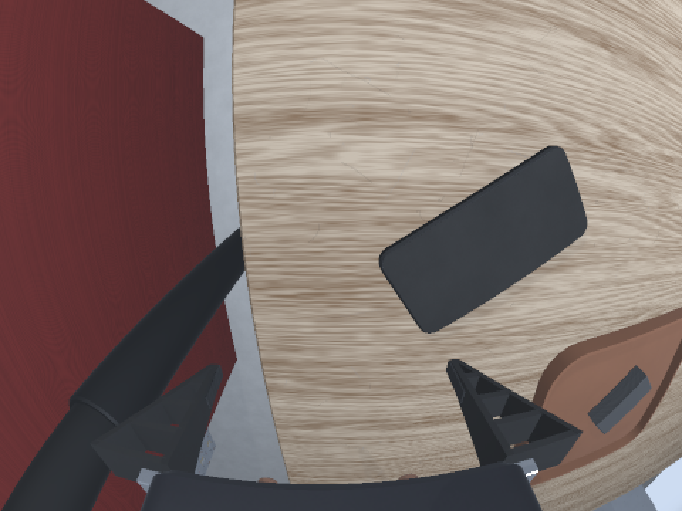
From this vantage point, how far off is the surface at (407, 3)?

Somewhere near 138 millimeters.

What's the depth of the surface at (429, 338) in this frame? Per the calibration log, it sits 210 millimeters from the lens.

It's 210 millimeters.

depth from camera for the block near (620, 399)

220 millimeters from the camera.

